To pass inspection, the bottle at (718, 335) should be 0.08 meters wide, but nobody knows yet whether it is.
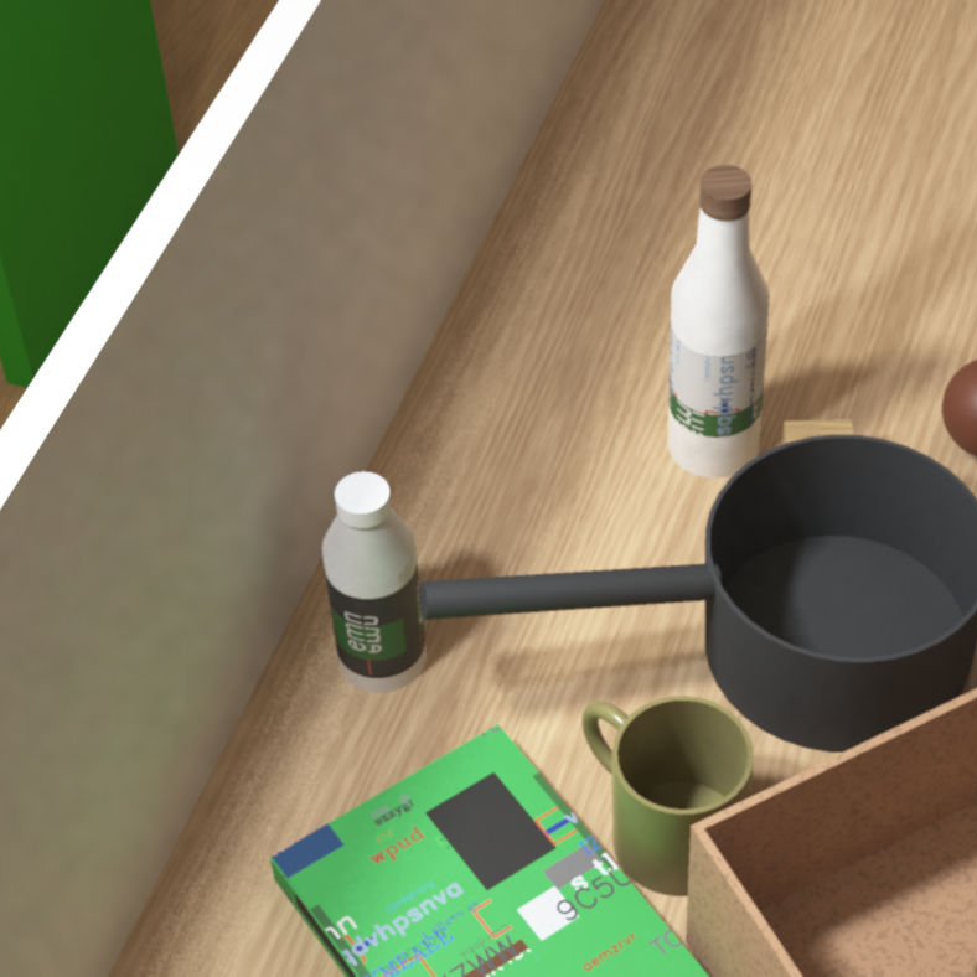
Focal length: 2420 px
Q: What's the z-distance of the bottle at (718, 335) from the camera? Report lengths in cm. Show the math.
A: Real size ≈ 5.8 cm
Edges: (671, 318), (766, 324)
Size in the image = √((766 - 671)² + (324 - 318)²) = 95 px
Depth = focal length · real size / size in the image = 2420 · 5.8 / 95 = 147.7 cm
